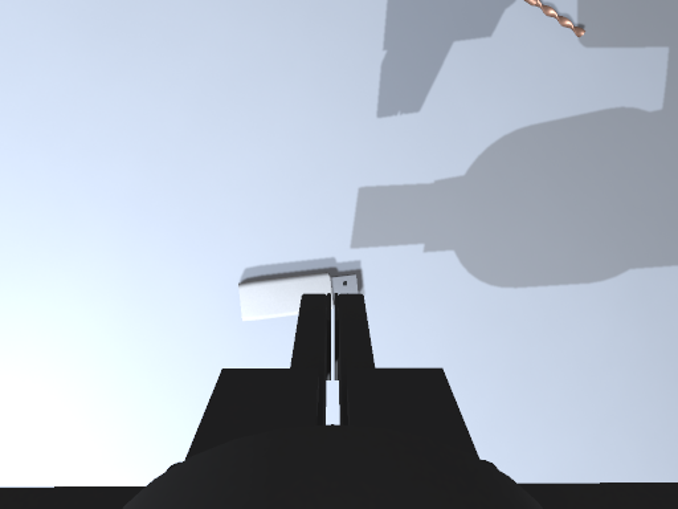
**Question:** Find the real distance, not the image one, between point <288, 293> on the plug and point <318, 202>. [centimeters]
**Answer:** Approximately 4.3 centimeters

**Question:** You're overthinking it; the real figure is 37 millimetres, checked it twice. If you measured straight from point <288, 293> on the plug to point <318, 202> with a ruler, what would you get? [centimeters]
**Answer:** 3.7 centimeters

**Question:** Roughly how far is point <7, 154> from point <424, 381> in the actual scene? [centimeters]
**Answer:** Approximately 16.1 centimeters

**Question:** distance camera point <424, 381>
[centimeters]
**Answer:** Approximately 6.6 centimeters

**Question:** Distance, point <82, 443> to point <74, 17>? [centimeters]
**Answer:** Approximately 14.7 centimeters

